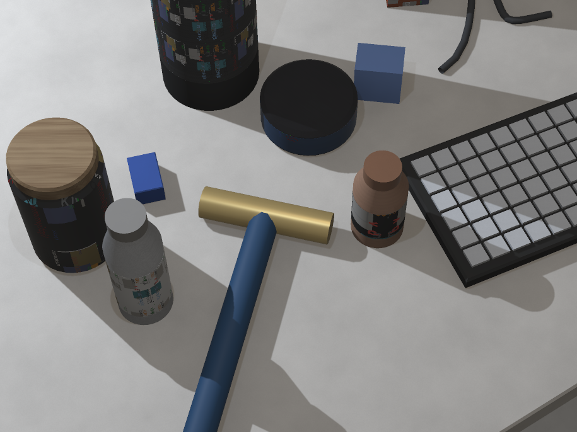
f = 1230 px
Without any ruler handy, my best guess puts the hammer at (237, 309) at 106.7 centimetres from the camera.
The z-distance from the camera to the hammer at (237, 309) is 96.4 centimetres.
